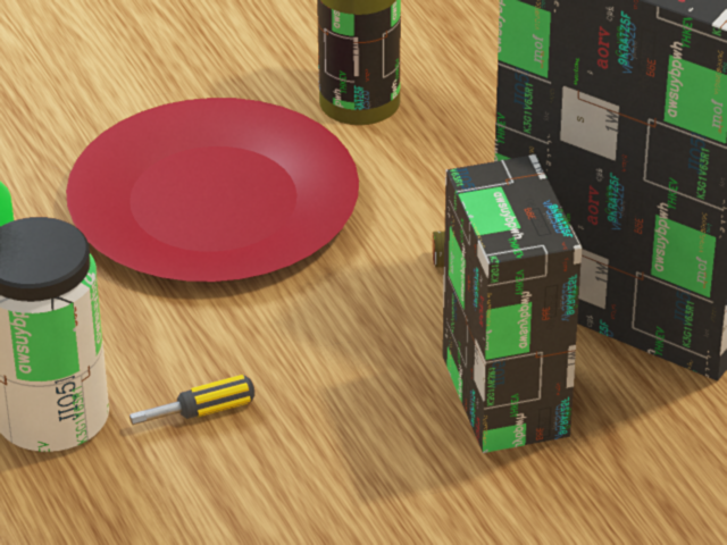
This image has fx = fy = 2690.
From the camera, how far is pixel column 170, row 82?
Approx. 6.9 ft

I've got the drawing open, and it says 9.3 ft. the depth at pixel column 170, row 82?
9.3 ft

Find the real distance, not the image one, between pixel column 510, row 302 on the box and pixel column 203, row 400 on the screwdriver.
Approx. 1 ft

